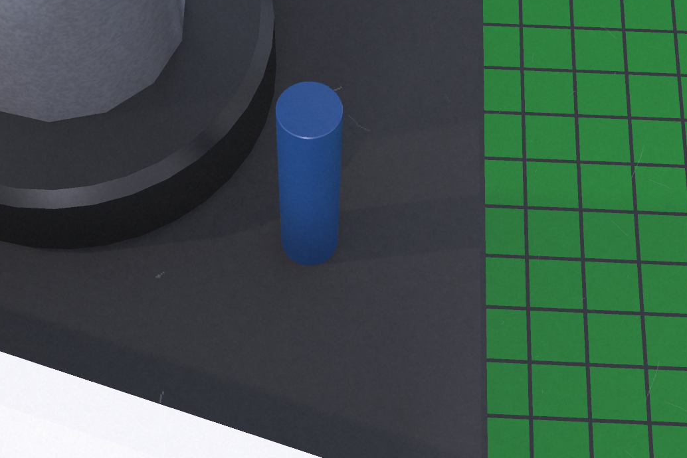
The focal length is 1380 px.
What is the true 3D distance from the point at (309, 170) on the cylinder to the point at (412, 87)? It comes to 9.4 cm.
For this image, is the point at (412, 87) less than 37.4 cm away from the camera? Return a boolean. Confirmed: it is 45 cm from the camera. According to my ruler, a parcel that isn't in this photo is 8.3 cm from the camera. false
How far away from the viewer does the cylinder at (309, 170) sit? 36.6 cm from the camera.
